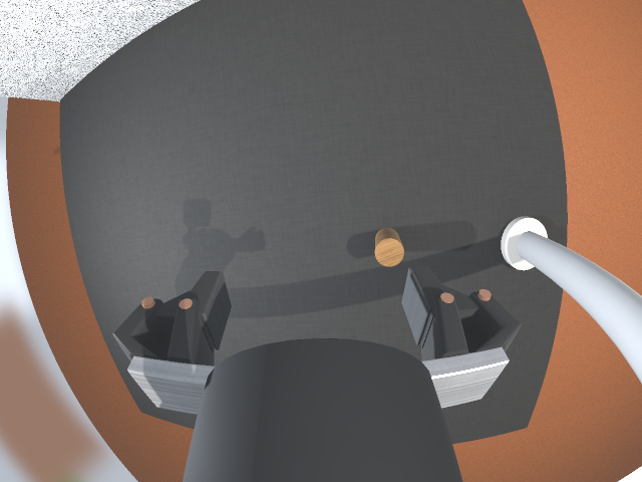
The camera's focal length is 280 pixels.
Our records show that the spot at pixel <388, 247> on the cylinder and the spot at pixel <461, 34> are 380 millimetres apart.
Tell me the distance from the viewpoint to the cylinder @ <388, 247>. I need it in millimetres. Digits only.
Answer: 362
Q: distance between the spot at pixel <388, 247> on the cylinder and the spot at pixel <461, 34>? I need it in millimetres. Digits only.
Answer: 380
